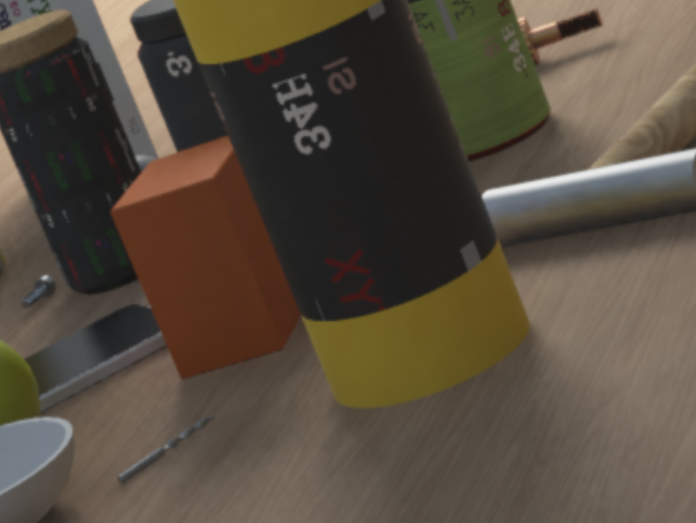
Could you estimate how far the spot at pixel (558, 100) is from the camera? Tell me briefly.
Depth: 136.7 centimeters.
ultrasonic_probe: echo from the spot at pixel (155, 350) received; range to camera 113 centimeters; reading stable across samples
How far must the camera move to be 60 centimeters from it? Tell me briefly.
That would be 53 centimeters.
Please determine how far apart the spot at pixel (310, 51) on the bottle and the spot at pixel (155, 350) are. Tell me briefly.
It comes to 26.4 centimeters.
